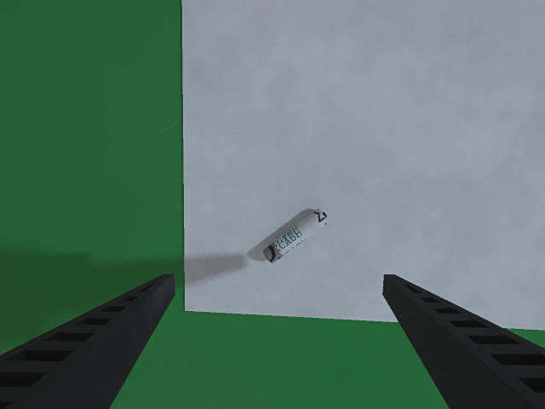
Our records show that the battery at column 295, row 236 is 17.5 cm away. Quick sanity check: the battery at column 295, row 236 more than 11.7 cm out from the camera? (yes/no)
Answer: yes
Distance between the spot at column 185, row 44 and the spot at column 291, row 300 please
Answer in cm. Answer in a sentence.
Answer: I get 17.1 cm.
